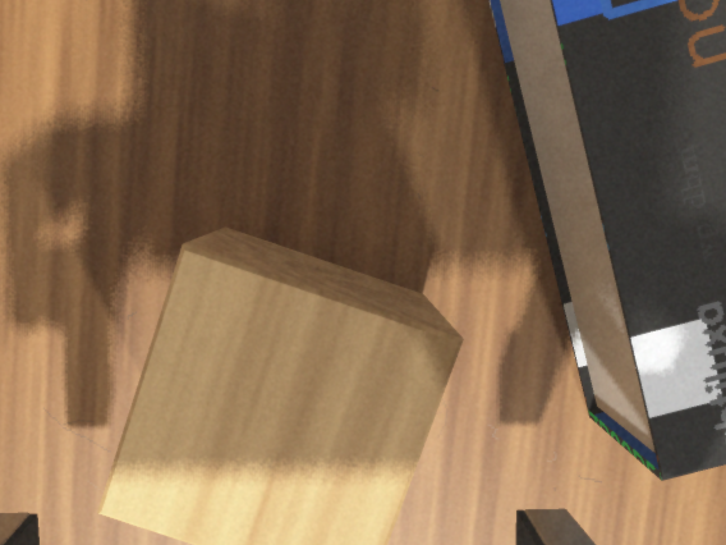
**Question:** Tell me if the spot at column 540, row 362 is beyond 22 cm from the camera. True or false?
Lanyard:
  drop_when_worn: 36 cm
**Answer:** False.

